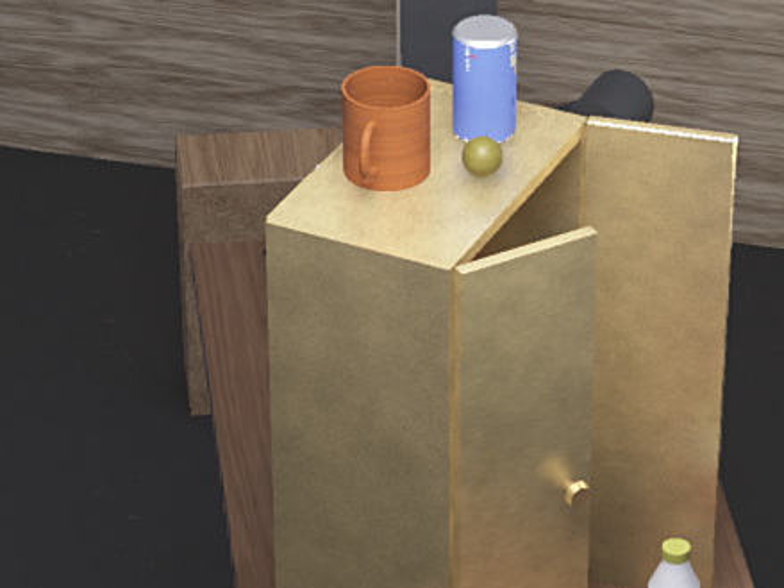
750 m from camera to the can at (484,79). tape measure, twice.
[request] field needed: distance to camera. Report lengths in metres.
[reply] That 750 m doesn't fit this picture. I'd estimate 3.96 m.
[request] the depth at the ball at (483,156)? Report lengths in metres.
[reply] approximately 3.92 m
